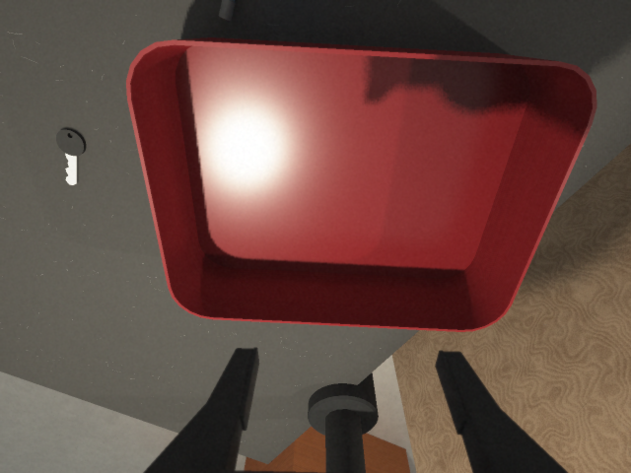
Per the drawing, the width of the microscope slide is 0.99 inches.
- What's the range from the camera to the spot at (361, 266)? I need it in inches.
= 13.3
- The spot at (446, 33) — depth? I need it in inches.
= 9.5
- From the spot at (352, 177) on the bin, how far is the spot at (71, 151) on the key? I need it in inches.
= 9.2
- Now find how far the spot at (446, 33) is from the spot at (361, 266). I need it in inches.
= 7.9
